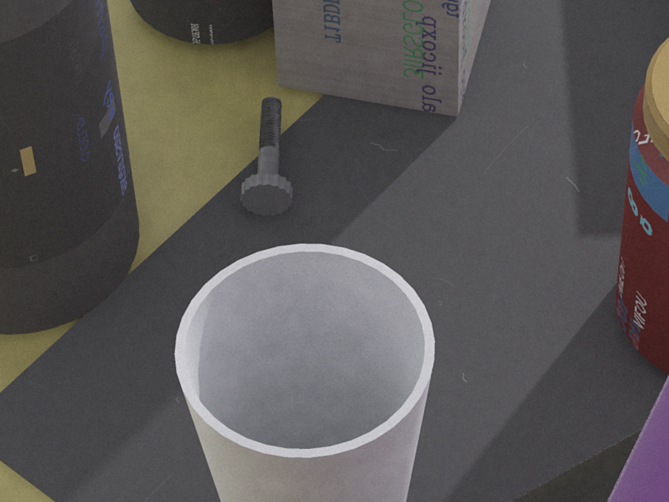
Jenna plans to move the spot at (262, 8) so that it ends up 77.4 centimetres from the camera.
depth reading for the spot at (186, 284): 96.3 centimetres
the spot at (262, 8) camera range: 102.1 centimetres
